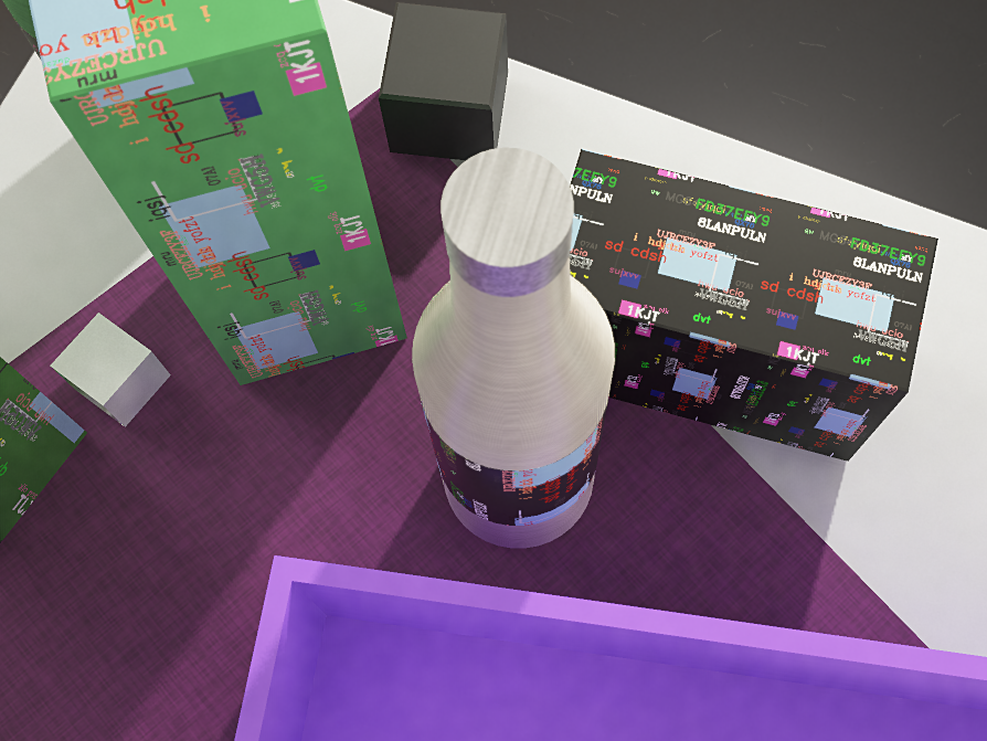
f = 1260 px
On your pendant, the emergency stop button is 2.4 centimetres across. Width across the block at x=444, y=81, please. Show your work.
Depth ≈ 51.5 cm
Endpoints: (382, 76), (505, 89)
Size in pixels = √((505 − 382)² + (89 − 76)²) = 124 px
Real size = depth × size in pixels / focal length = 51.5 × 124 / 1260 = 5.1 cm
